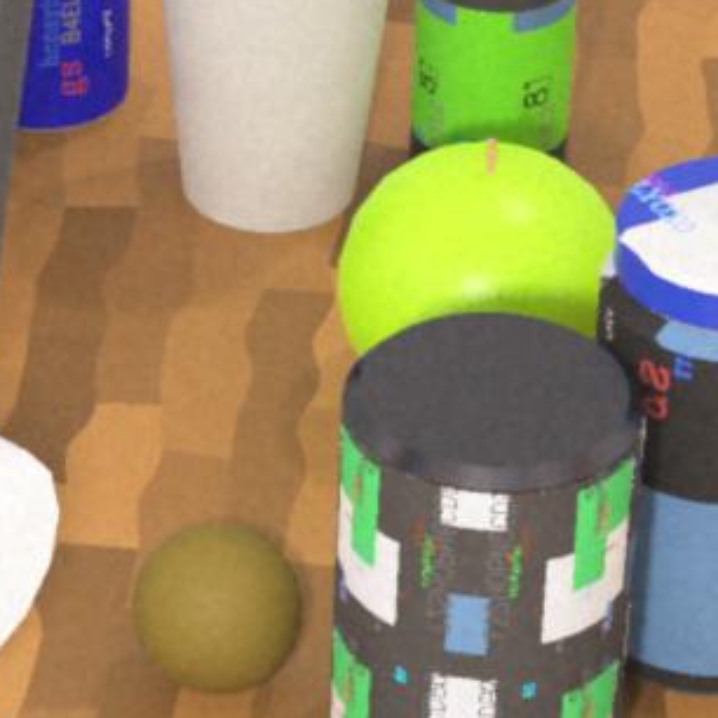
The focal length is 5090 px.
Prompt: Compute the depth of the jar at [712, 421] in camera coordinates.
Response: around 1.27m

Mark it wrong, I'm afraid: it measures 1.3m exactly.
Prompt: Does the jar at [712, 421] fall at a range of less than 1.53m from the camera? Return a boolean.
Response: true

